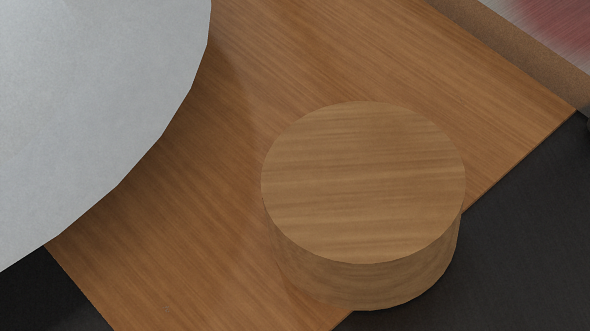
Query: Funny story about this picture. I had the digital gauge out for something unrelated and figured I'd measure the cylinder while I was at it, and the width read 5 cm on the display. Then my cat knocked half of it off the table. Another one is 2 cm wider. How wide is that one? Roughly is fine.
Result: Going by the figure you gave, it's 7 cm.
